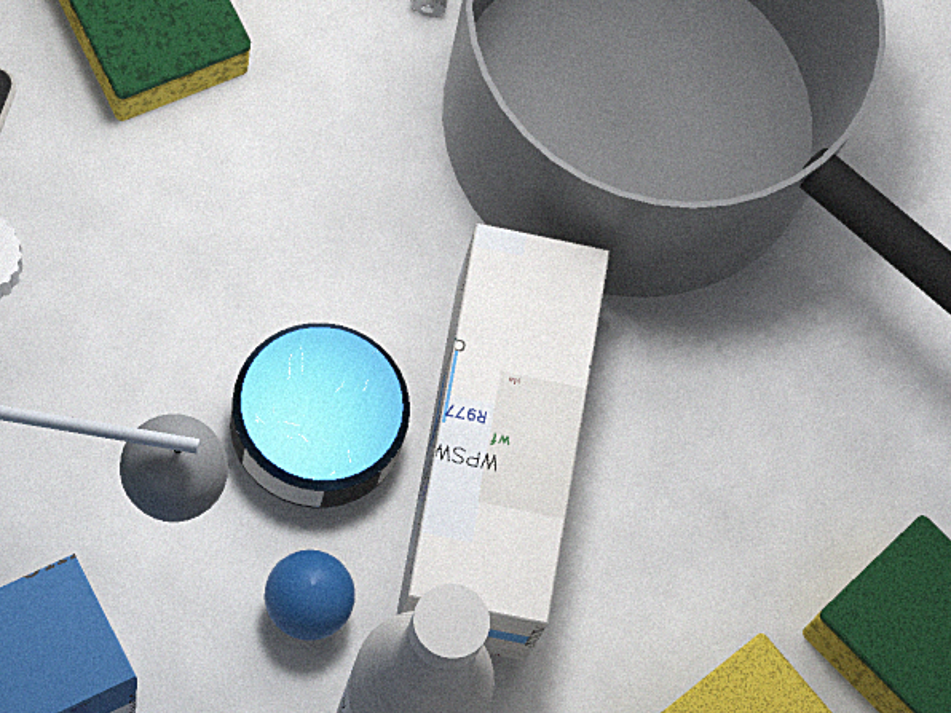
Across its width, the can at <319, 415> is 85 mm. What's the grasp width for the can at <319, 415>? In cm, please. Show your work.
Physical span ≈ 8.5 cm, as given
No estimate is needed, so the answer is 8.5 cm.
